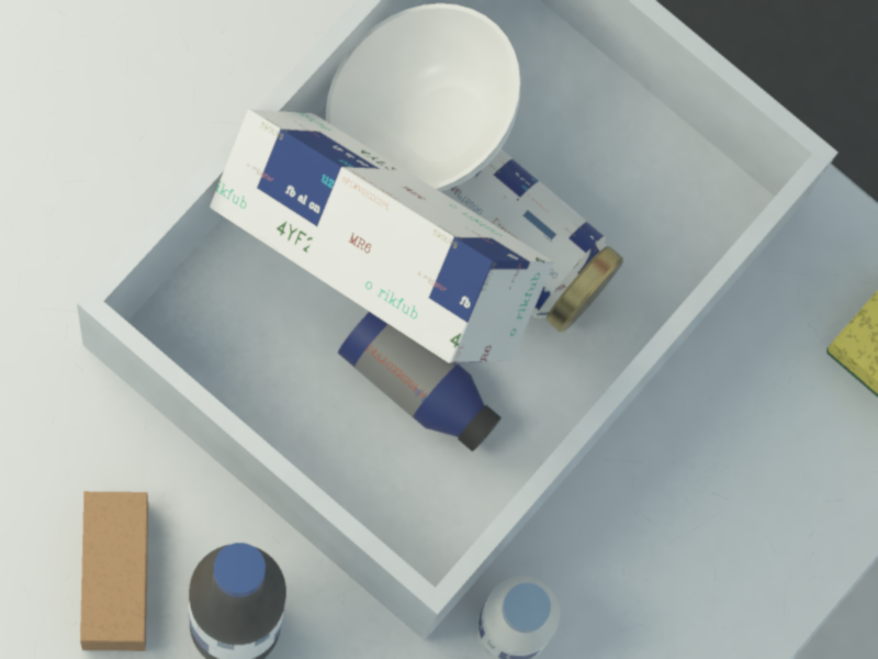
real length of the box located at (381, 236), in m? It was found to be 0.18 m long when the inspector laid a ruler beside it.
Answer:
0.18 m
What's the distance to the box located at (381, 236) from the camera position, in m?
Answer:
~1.64 m
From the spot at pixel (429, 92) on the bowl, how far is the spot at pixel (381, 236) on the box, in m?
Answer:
~0.15 m
